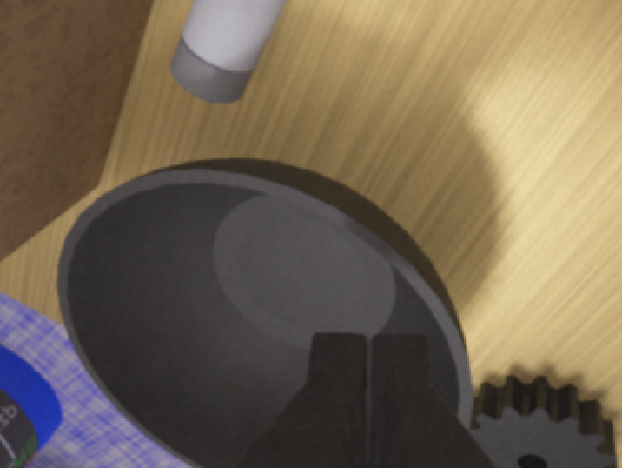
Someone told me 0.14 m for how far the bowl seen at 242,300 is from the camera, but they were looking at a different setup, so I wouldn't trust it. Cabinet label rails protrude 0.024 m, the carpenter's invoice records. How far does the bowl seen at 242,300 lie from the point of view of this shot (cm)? around 19.6 centimeters
